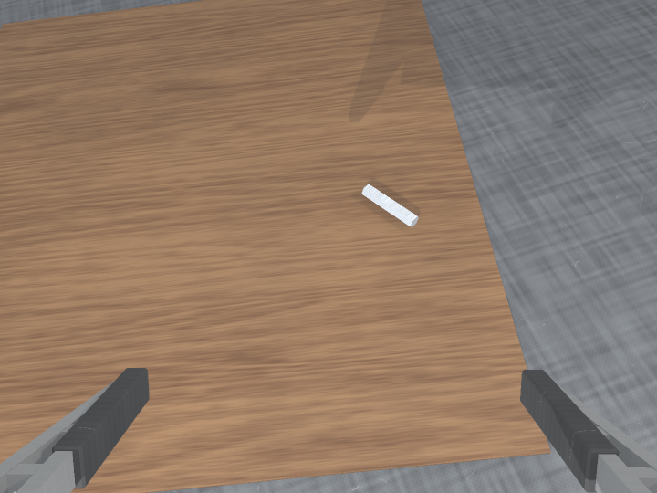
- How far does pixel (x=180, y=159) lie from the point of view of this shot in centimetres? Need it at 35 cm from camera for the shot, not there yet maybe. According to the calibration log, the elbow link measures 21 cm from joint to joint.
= 40.4
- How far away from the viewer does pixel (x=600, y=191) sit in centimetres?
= 36.2
